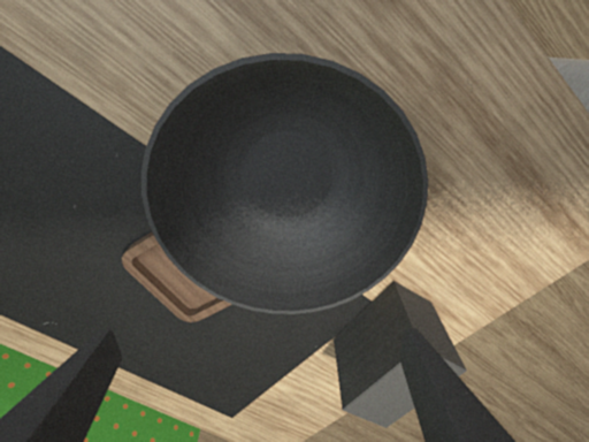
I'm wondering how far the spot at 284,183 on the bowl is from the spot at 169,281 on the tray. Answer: Approximately 14.7 cm
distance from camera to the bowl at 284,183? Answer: Approximately 25.5 cm
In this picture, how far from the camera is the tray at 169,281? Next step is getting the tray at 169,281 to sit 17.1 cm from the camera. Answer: Approximately 30.5 cm
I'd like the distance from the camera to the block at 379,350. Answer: Approximately 27.6 cm
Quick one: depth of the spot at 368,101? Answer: Approximately 18.9 cm
